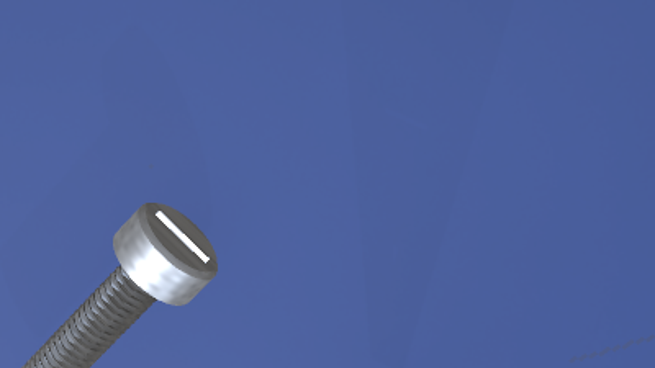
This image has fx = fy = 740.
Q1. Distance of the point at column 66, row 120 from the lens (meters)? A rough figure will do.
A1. Around 0.11 m

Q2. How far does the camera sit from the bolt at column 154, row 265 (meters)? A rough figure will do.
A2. Around 0.1 m

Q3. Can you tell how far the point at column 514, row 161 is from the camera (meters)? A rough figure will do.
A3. Around 0.11 m

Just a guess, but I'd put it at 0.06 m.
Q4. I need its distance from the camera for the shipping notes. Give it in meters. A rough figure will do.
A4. Around 0.11 m

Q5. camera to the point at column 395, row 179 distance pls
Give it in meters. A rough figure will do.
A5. Around 0.11 m

